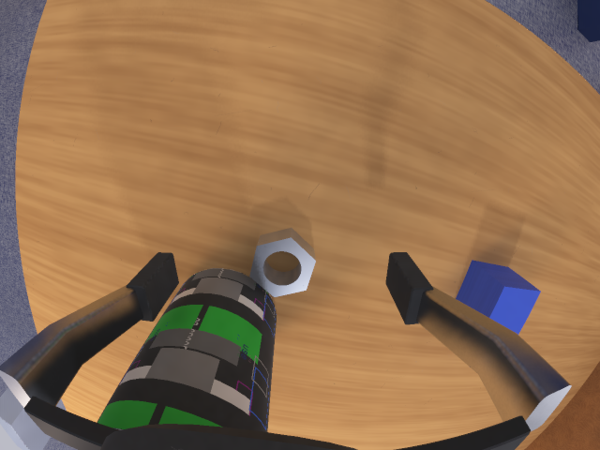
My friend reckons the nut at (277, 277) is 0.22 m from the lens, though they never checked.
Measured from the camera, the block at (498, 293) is 0.14 m away.
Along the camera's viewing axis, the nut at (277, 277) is 0.16 m out.
